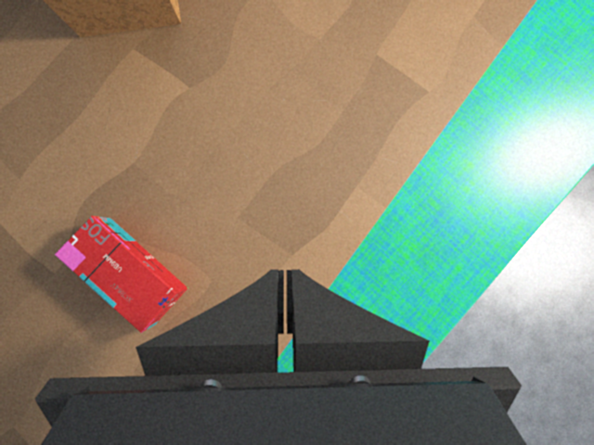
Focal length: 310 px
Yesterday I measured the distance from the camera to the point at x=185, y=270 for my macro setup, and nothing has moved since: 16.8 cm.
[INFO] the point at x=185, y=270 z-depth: 16.8 cm.
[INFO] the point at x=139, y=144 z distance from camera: 17.2 cm.
